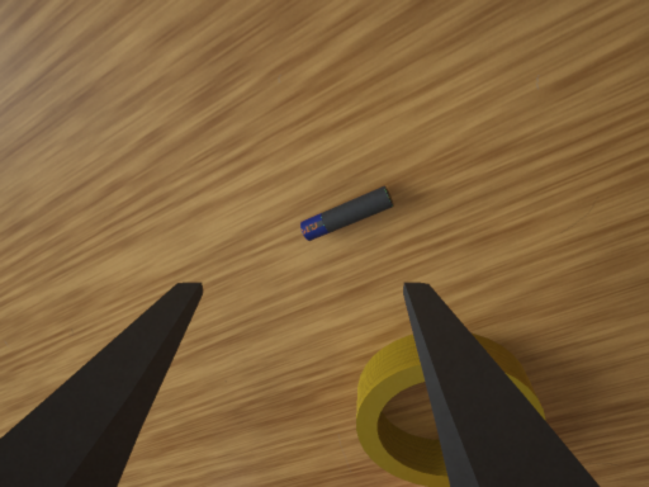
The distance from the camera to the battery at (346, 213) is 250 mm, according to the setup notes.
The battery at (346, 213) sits 250 mm from the camera.
